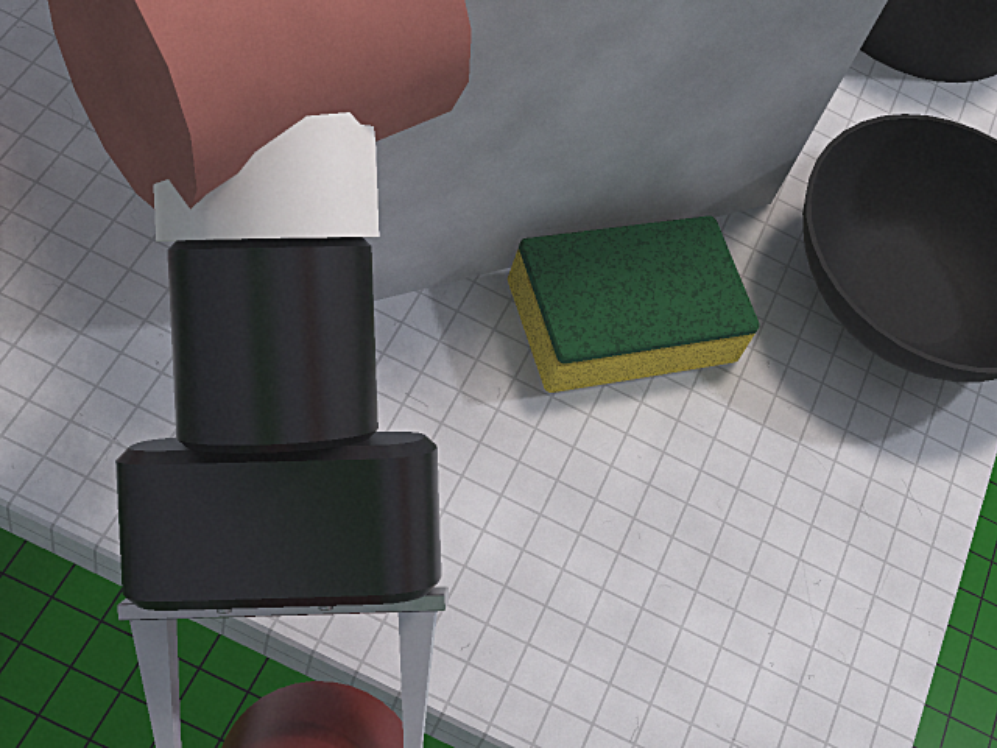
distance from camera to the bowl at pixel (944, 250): 89.5 centimeters
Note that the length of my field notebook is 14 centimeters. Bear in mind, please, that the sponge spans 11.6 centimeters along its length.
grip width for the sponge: 7.9 centimeters
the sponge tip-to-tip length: 11.6 centimeters
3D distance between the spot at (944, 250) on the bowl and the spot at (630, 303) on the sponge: 22.1 centimeters
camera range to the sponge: 77.6 centimeters
